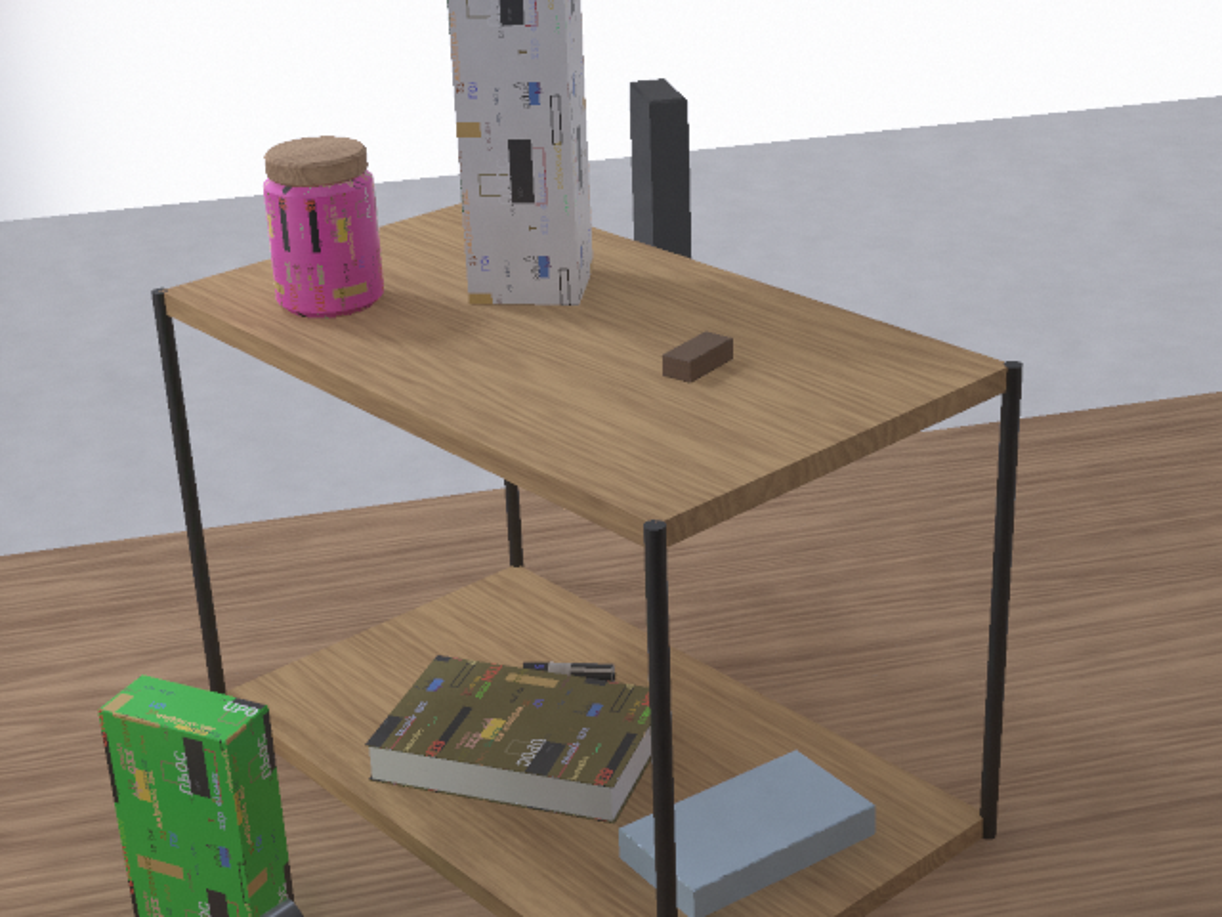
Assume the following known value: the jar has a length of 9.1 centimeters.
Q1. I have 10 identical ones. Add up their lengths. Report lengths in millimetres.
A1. It works out to 910 mm.

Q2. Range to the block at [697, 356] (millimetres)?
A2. That's 897 mm.

